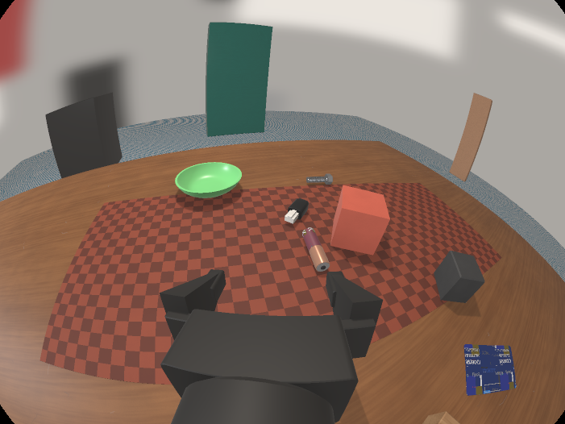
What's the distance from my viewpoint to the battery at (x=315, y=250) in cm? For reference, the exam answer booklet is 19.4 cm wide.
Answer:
20.3 cm from the camera.
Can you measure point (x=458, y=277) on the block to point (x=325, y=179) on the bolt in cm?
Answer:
roughly 24.4 cm
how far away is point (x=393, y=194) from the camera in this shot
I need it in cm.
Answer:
34.5 cm.
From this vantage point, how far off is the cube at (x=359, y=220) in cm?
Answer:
Its depth is about 20.1 cm.
